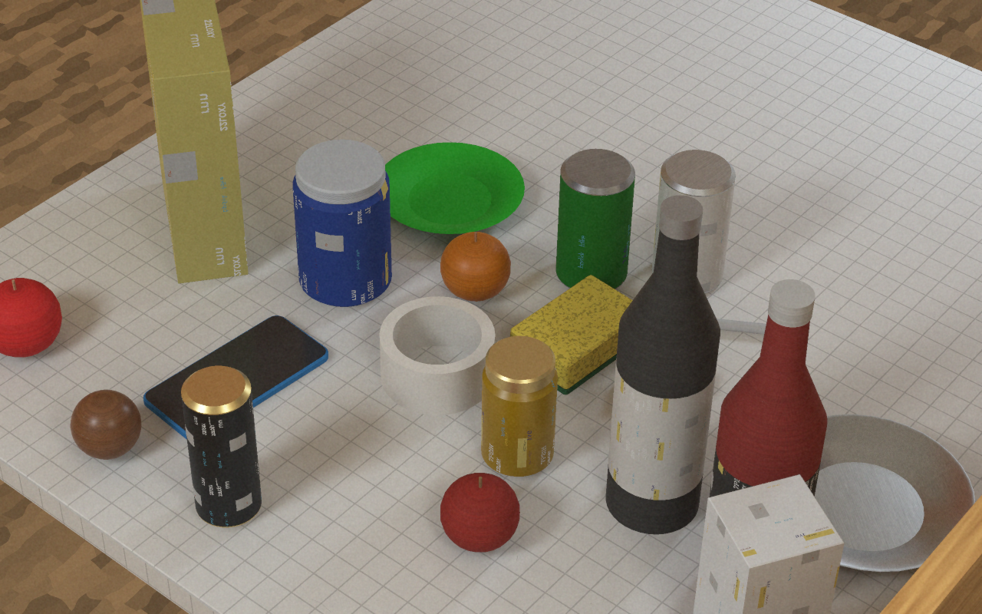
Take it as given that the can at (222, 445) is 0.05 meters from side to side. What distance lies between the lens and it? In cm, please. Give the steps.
Physical size = 5.0 cm (as stated)
Edges: (188, 450), (255, 443)
Size in pixels = sqrt((255 - 188)^2 + (450 - 443)^2) = 67 px
Focal length ≈ 1920 px
Depth = focal length * physical size / size in pixels = 1920 * 5.0 / 67 = 143.3 cm
